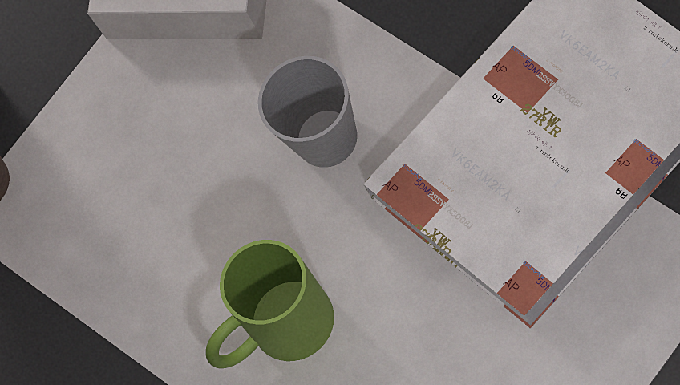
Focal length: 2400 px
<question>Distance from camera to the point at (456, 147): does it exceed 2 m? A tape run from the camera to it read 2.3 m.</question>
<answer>yes</answer>
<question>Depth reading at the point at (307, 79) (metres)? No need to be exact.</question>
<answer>It's 2.3 m away.</answer>
